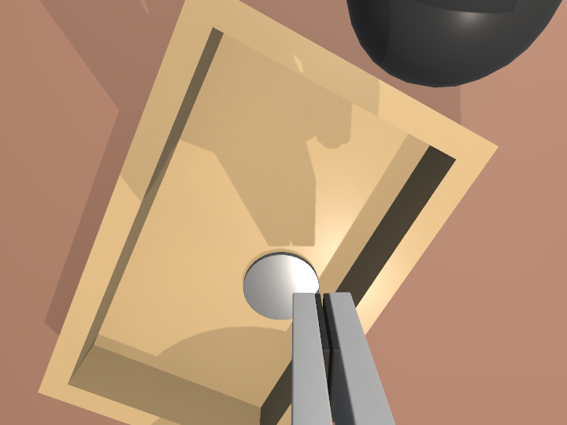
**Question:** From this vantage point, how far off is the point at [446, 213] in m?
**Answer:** About 0.102m

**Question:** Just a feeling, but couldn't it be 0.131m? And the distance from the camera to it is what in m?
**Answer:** About 0.102m

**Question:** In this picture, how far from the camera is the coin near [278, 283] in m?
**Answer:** About 0.128m

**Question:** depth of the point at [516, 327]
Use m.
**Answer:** About 0.141m

